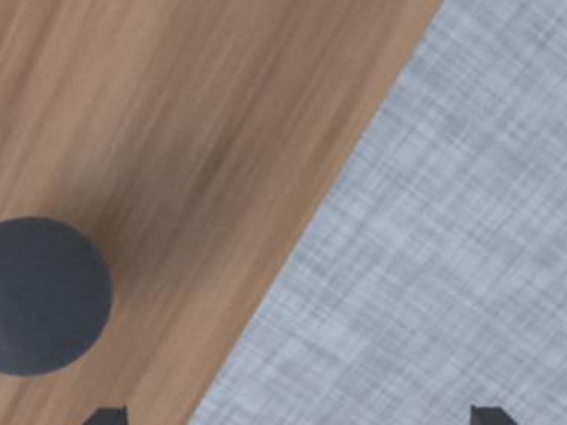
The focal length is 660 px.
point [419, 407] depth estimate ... 211 mm
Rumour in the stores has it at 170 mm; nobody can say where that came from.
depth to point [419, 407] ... 211 mm
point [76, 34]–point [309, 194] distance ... 79 mm
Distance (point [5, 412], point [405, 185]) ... 146 mm
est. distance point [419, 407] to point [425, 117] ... 92 mm
